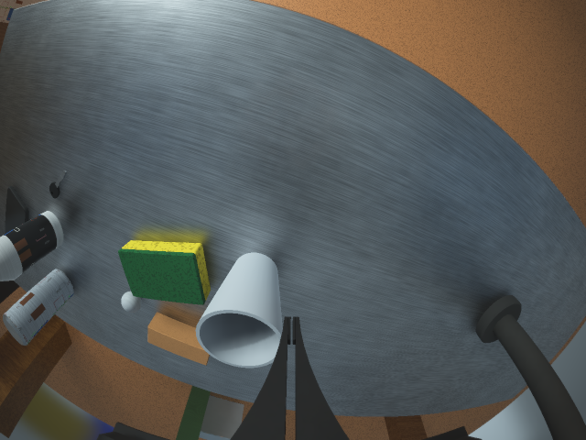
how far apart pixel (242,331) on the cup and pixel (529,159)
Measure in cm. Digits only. 38.2
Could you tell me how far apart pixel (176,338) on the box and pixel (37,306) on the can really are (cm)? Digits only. 21.6
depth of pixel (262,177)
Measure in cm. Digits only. 22.3
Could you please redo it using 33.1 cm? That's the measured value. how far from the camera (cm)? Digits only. 33.1
